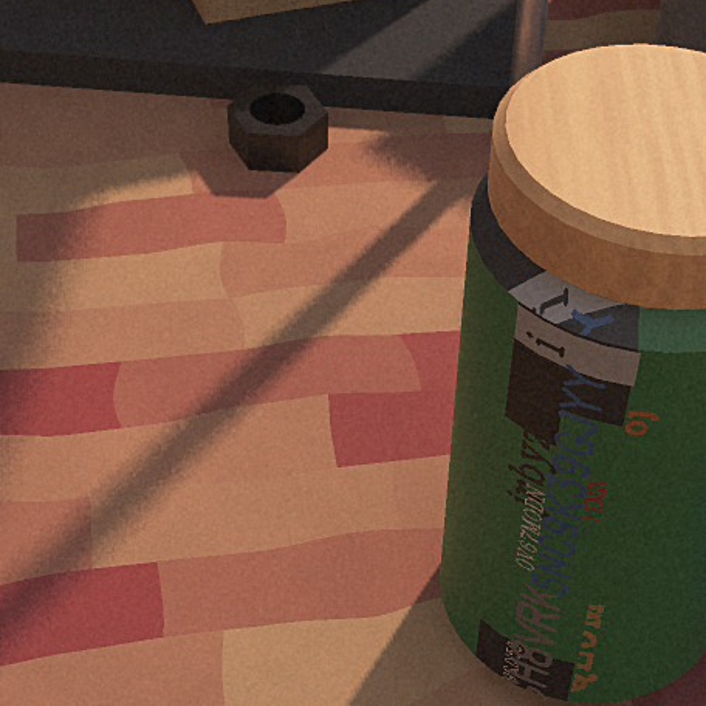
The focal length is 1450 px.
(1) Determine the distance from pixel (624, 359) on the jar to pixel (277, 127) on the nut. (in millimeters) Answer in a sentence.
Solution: In the real scene, pixel (624, 359) on the jar and pixel (277, 127) on the nut are separated by 217 mm, point to point.
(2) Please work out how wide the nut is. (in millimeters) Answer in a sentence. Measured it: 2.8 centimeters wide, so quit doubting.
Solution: Width-wise, the nut comes in at 28 mm.
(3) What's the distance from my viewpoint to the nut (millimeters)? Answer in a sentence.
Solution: Seen from the camera, the nut lies at a depth of 406 mm.
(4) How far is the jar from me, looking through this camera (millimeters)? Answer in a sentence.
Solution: Seen from the camera, the jar lies at a depth of 222 mm.
